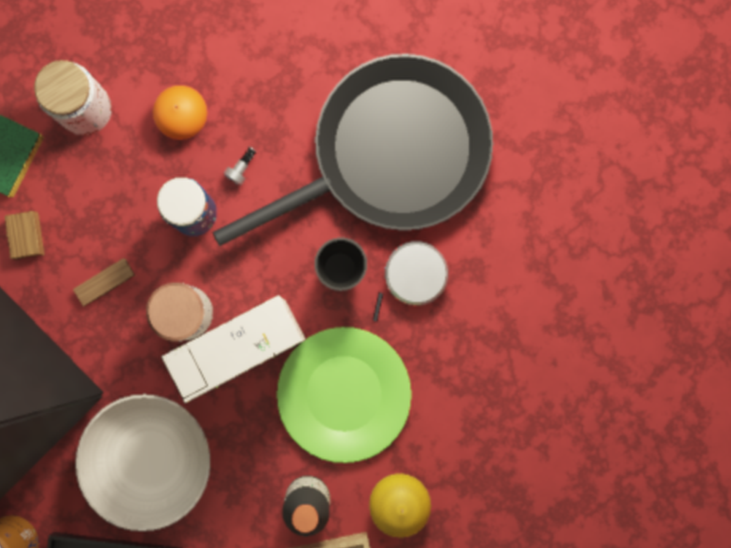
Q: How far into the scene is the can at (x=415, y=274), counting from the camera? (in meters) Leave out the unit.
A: 1.46
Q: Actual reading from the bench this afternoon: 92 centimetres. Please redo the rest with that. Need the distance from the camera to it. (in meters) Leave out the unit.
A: 0.92
